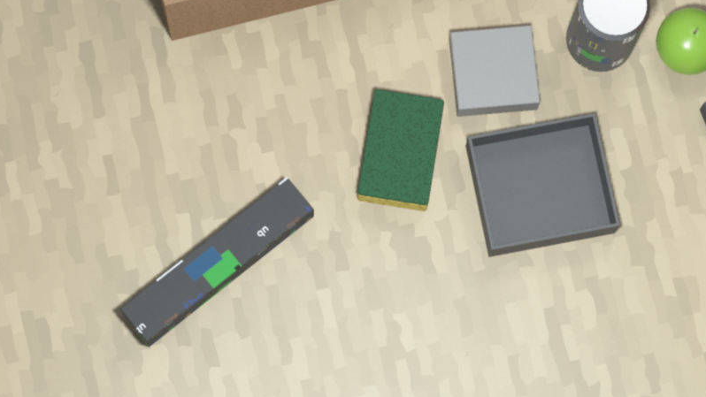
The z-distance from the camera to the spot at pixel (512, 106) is 2.33 meters.
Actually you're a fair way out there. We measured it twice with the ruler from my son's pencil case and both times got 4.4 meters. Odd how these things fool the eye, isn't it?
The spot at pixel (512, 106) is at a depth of 4.4 meters.
